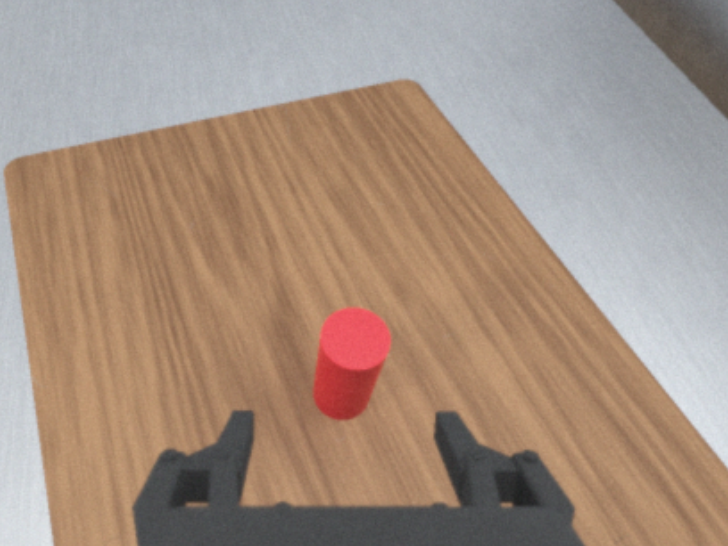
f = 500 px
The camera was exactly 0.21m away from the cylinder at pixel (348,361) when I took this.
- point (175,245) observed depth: 0.31m
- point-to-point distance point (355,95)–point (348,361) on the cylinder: 0.28m
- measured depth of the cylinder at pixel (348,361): 0.21m
